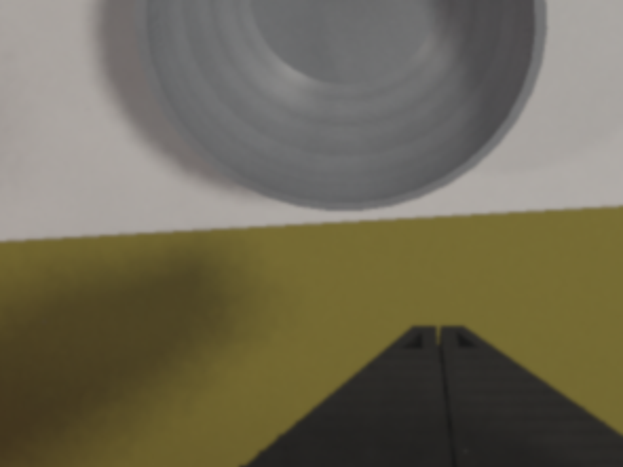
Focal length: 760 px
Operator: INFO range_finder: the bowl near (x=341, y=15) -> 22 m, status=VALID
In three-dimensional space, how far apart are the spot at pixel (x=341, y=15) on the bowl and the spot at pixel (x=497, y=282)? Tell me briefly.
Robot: Close to 12.1 cm.
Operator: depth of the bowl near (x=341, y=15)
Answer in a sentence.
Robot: About 22.1 cm, going by the photo. Is 22 m a typo?
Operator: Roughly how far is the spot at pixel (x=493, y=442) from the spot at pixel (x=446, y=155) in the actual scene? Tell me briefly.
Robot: I get 11.1 cm.
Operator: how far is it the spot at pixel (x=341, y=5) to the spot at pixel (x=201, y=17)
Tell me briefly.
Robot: Straight line: 4 cm.
